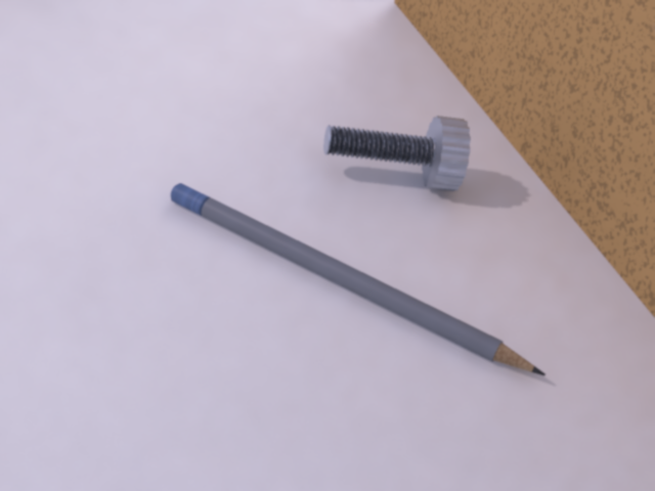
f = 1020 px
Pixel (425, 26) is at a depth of 53.4 cm.
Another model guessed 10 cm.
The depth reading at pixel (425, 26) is 53.4 cm.
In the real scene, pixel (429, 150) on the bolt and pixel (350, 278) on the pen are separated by 8.4 cm, point to point.
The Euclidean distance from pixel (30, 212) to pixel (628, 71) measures 21.8 cm.
